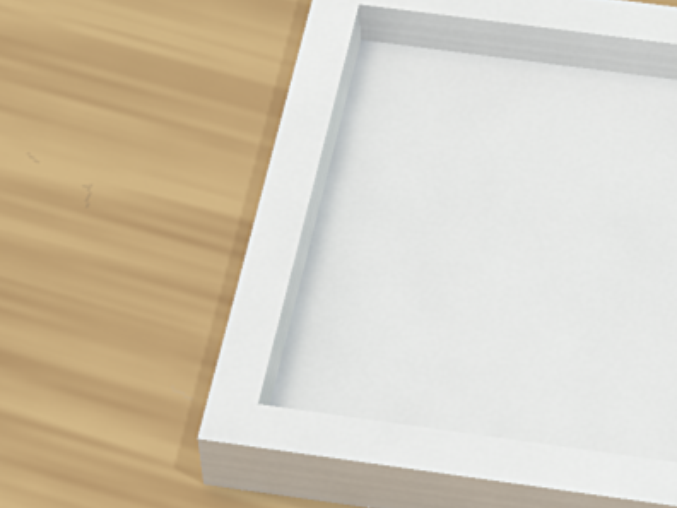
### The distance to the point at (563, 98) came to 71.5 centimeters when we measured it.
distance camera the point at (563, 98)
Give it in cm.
71.5 centimeters

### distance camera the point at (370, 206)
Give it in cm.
70.2 centimeters

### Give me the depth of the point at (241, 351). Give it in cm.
67.2 centimeters

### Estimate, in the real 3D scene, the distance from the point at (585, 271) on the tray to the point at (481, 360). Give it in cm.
2.6 centimeters

